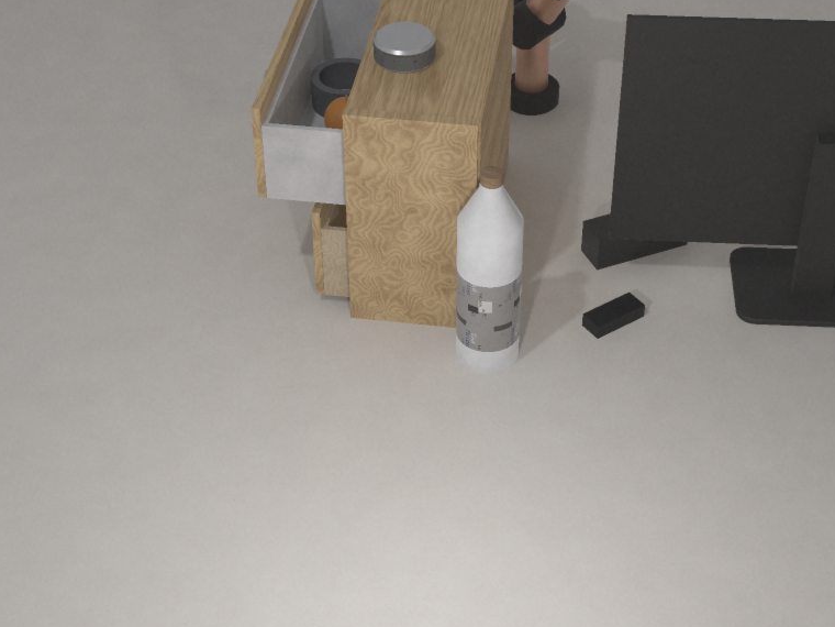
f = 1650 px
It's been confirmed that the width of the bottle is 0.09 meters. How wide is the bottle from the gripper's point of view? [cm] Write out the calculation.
Real size = 9.0 cm (your figure)
There's nothing to calculate: the width is 9.0 cm.
